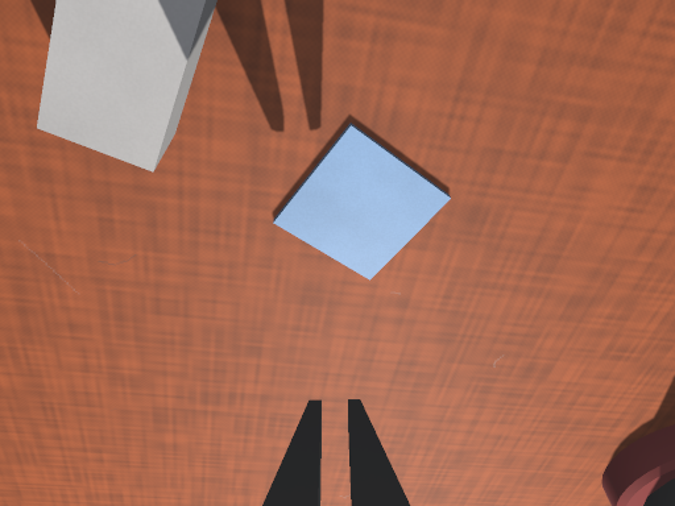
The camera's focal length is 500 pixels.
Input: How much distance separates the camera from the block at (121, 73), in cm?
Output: About 12.6 centimetres from the camera.
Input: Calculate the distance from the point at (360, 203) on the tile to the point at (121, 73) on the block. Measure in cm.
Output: Around 8.7 centimetres.
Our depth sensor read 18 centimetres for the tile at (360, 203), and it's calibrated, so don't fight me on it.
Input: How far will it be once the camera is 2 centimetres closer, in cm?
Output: Going by the figure you gave, it's 16 centimetres.
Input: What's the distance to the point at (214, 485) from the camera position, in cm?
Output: The depth is 28.5 centimetres.
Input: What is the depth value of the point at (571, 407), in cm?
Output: 25.8 centimetres.
